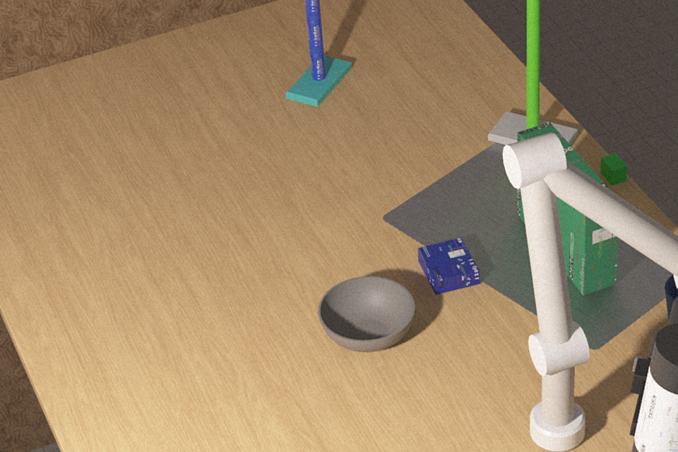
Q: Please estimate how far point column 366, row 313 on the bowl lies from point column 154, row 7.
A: Approximately 0.9 metres
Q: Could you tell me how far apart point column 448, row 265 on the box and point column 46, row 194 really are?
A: Approximately 0.7 metres
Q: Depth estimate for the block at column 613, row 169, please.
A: Approximately 2.8 metres
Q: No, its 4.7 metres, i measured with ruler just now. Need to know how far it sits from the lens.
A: 4.7 metres
